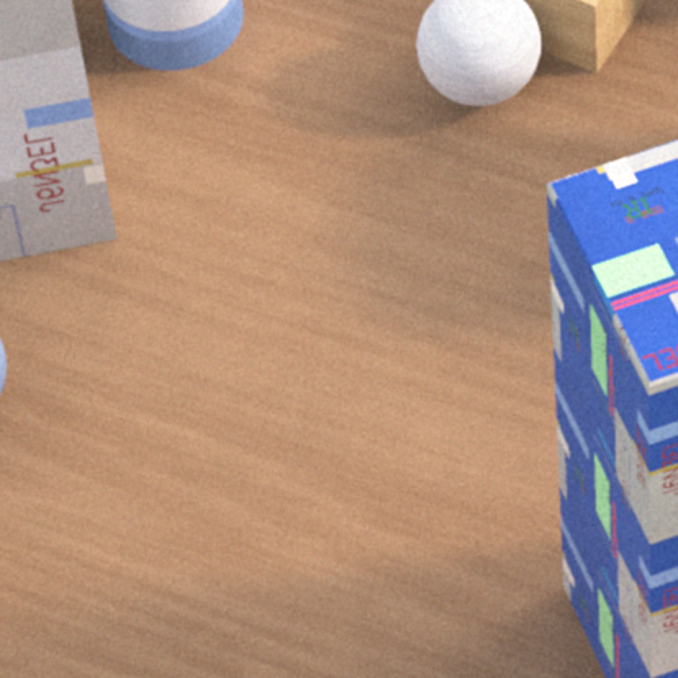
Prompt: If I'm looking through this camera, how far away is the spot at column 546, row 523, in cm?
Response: Approximately 117.3 centimetres

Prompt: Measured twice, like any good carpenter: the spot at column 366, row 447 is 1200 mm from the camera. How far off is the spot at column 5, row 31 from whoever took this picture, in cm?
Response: Approximately 116 centimetres

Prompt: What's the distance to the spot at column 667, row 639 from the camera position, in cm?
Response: Approximately 106.8 centimetres

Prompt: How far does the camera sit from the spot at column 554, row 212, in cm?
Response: Approximately 100.5 centimetres

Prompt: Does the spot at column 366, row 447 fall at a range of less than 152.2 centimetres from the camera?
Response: Yes

